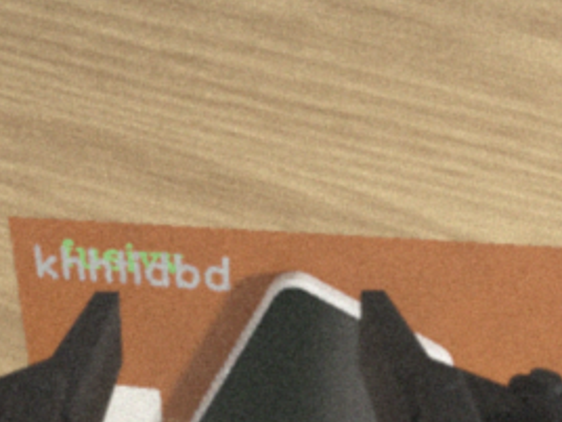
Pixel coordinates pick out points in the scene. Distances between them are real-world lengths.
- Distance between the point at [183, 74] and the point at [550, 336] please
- Roughly 5.9 in.
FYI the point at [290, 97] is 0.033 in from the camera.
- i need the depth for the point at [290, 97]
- It looks closer to 7.8 in, so I'd double-check that 0.033 in.
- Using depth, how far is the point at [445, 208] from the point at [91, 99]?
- They're about 4.9 in apart.
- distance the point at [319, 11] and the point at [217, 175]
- Approximately 2.5 in.
